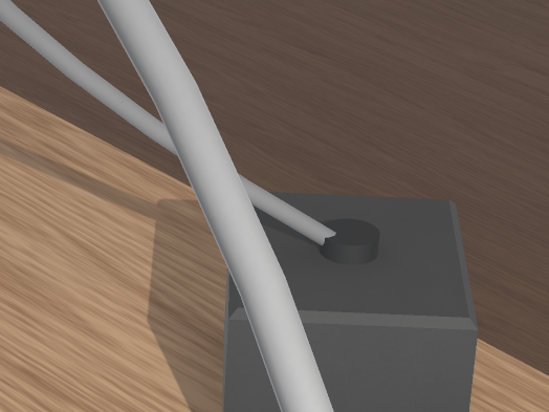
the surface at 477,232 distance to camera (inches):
91
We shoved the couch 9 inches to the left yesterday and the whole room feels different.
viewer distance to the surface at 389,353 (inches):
20
